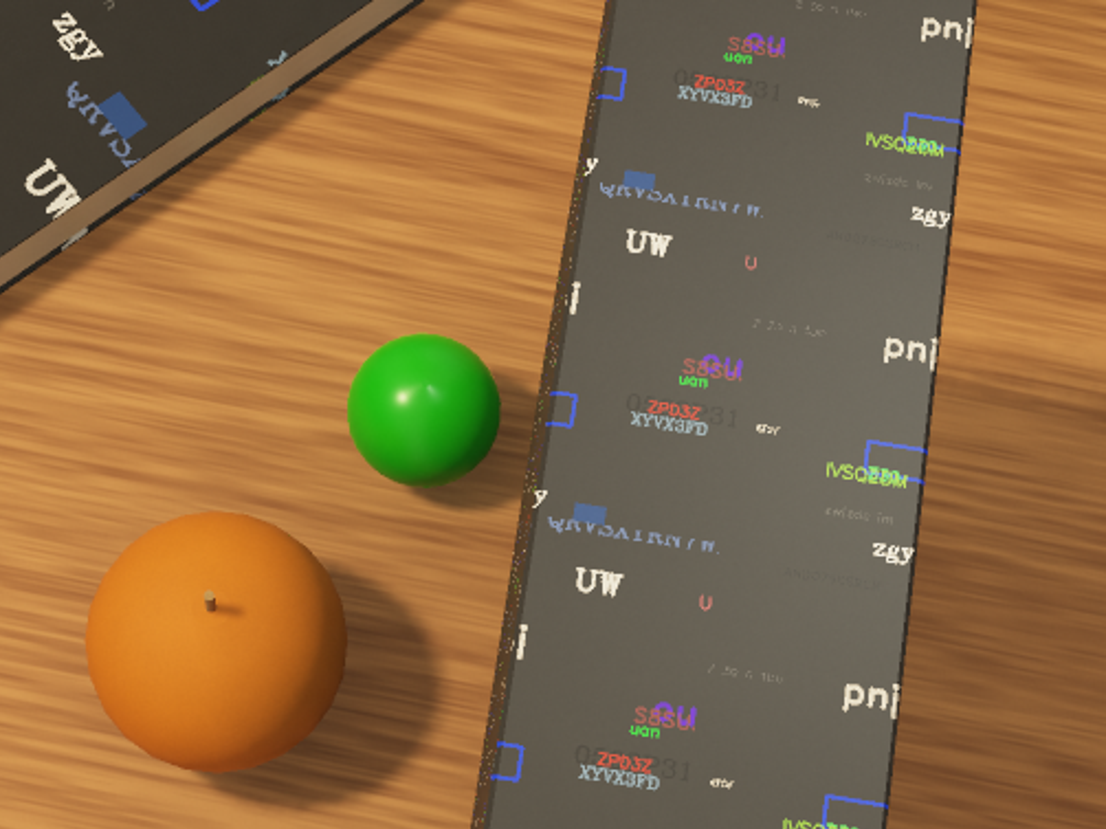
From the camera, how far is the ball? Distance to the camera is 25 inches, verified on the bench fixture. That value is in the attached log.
I'll go with the given 25 inches.
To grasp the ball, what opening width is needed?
1.3 inches wide.
